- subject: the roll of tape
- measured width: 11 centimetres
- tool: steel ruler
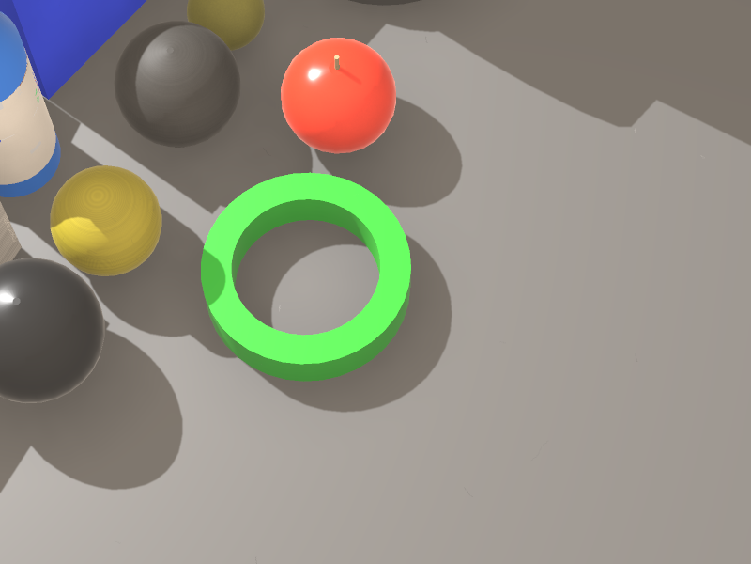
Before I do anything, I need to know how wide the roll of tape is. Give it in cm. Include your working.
Real size = 11.0 cm (from the question)
So the width is 11.0 cm.
